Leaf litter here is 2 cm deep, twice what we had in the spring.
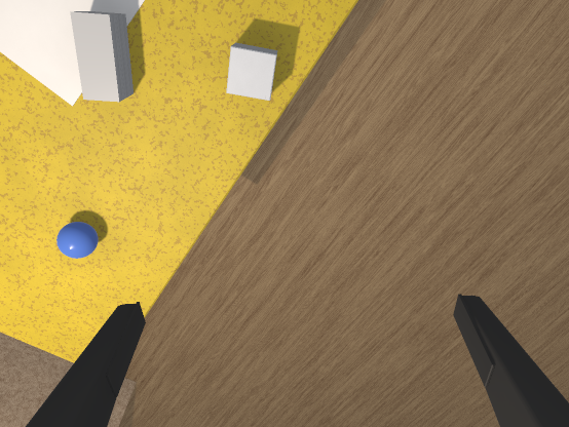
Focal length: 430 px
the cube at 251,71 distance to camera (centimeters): 37
